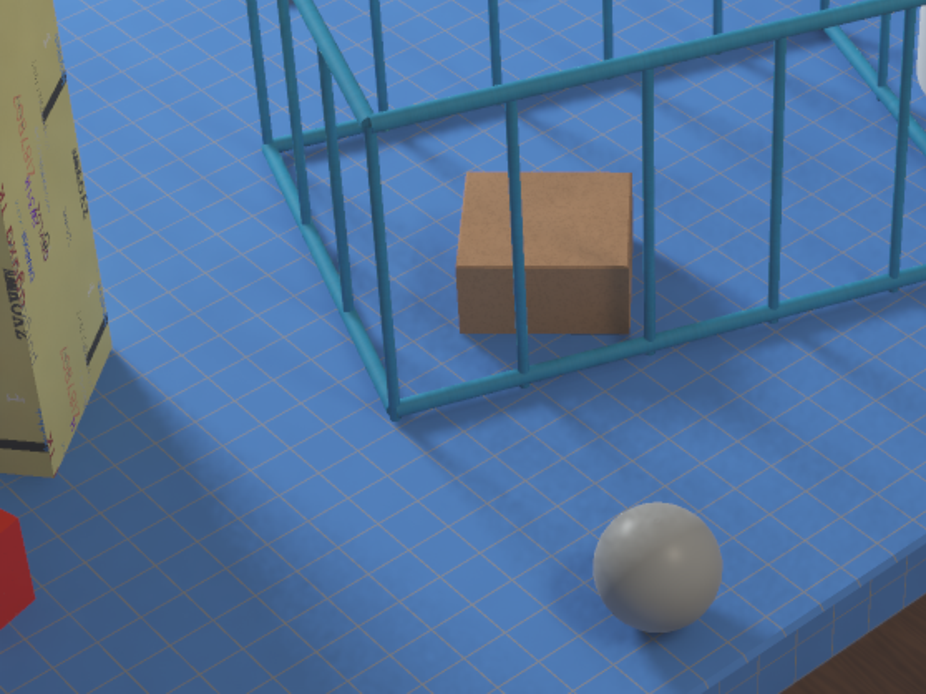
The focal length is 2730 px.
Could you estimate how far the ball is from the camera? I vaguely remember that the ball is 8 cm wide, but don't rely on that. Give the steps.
True size ≈ 4.2 cm
Opposite edges: (593, 567), (721, 567)
Size in the image = 721 - 593 = 128 px
Depth = focal length * true size / size in the image = 2730 * 4.2 / 128 = 89.6 cm
